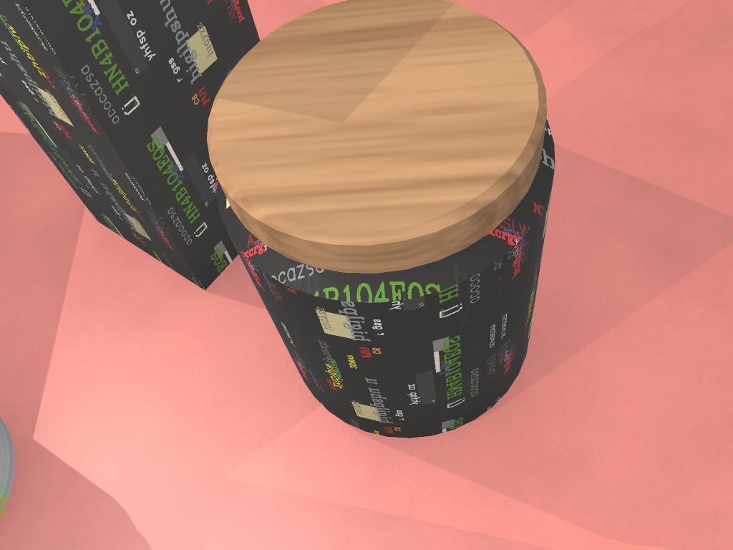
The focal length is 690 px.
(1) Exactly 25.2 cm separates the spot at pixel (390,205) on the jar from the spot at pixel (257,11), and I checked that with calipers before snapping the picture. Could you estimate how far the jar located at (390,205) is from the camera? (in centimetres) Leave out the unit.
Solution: 13.4
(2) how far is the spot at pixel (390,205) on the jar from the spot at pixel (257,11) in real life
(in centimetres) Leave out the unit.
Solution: 25.2
